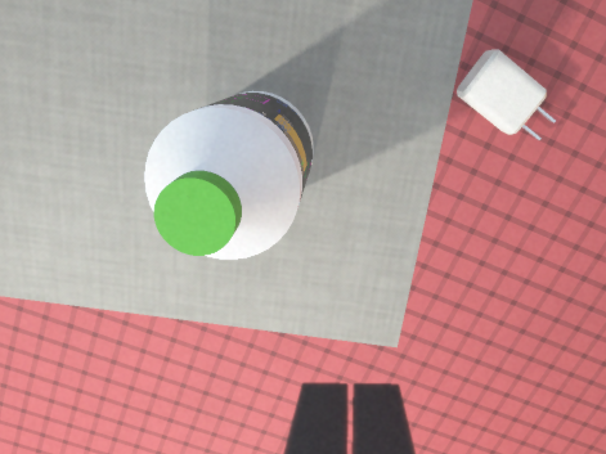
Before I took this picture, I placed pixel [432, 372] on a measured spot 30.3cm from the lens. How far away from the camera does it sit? 30.3cm.
